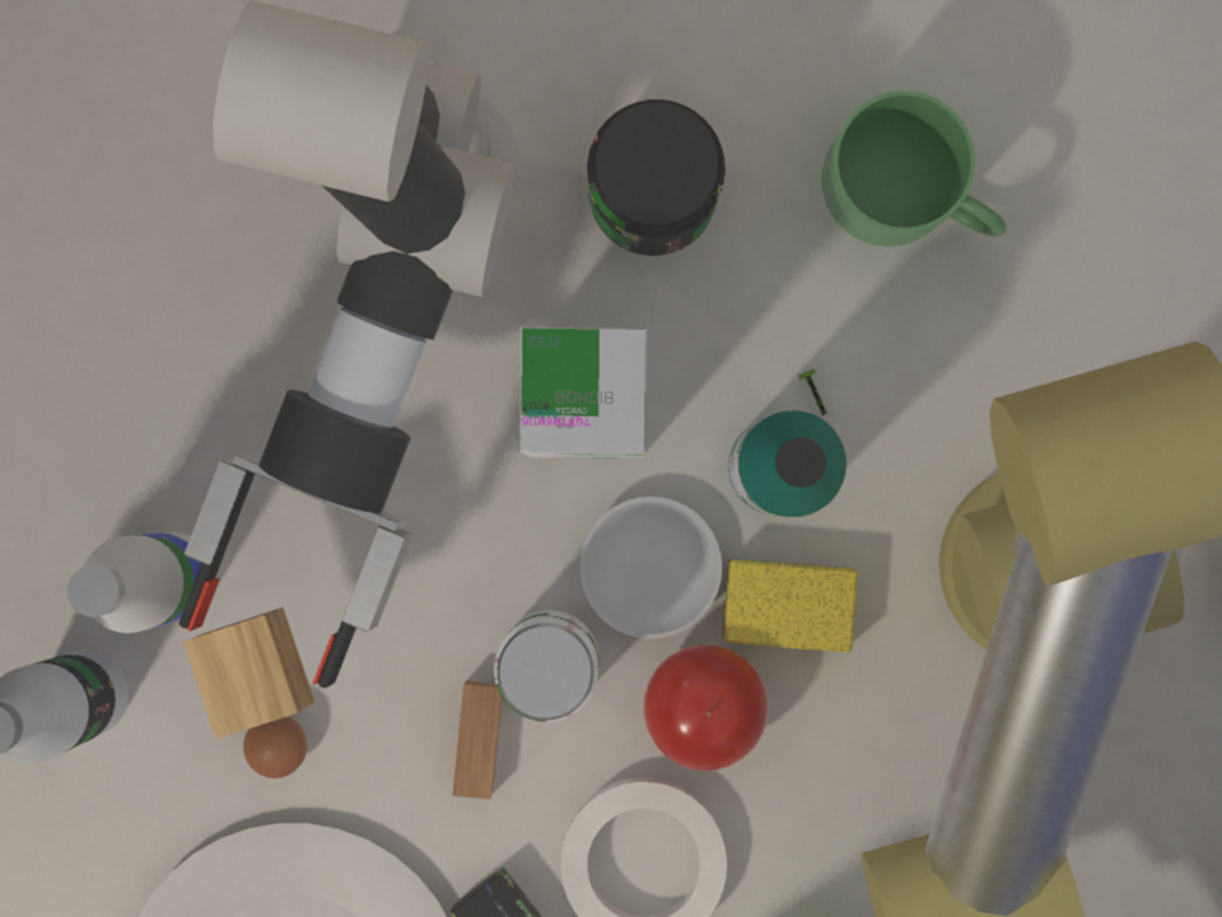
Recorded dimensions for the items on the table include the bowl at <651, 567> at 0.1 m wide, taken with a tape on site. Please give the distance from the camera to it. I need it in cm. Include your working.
True size ≈ 10.0 cm (as stated)
Opposite edges: (581, 568), (721, 568)
Apparent size = 721 - 581 = 140 px
Focal length ≈ 2220 px
Depth = focal length * true size / apparent size = 2220 * 10.0 / 140 = 158.6 cm
